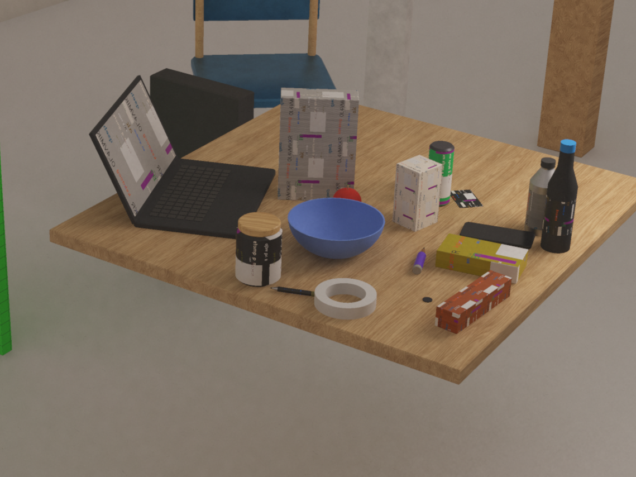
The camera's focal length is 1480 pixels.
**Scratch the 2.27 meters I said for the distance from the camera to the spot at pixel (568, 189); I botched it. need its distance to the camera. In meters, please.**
2.93

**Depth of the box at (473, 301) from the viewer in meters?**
2.71

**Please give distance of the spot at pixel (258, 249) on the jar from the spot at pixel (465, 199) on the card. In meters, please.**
0.62

